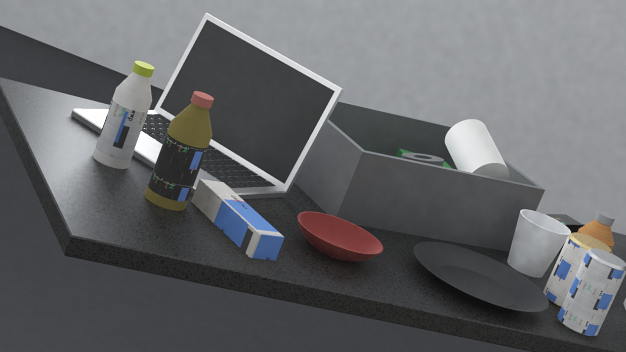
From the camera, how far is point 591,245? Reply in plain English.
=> It's 2.48 m away.
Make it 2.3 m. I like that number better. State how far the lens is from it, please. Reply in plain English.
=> Depth: 2.48 m.
